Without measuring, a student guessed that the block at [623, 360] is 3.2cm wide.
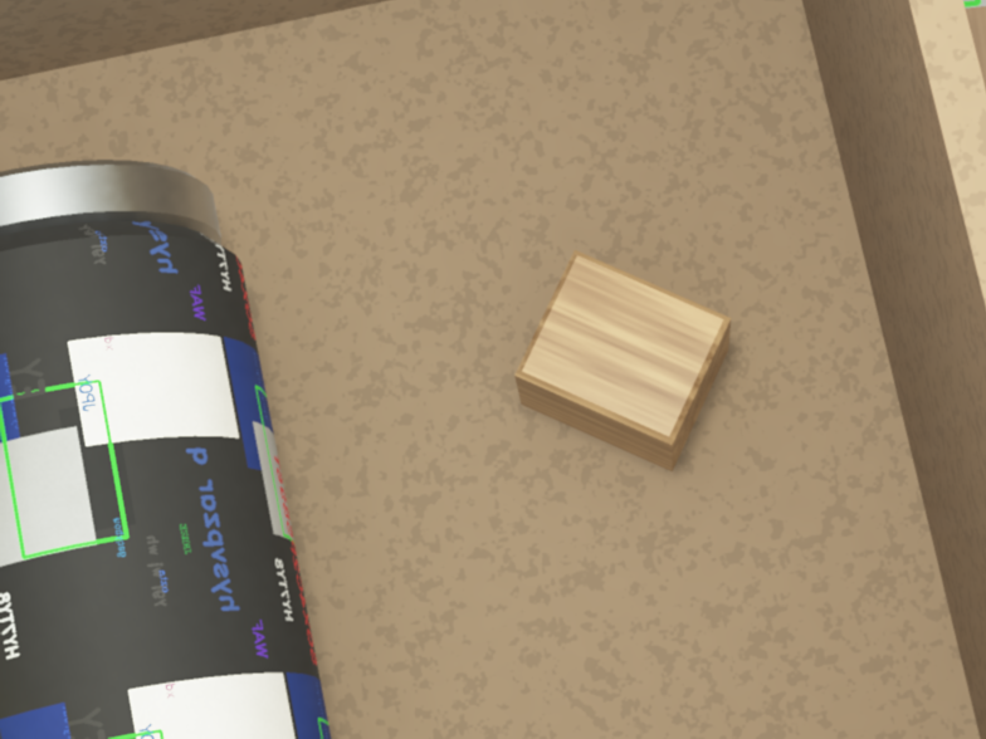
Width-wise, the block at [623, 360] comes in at 4.4cm.
